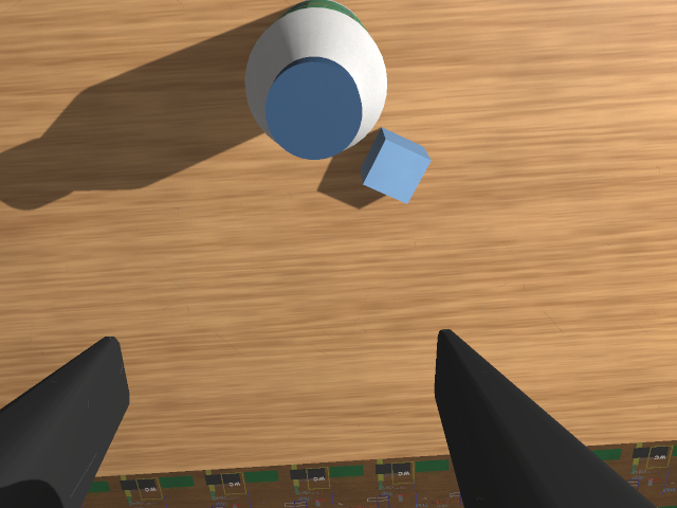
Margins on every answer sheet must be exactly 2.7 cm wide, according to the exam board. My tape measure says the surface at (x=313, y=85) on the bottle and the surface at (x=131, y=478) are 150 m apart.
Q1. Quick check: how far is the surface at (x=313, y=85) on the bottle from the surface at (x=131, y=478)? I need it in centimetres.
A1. About 151 cm, going by the photo. Is 150 m a typo?

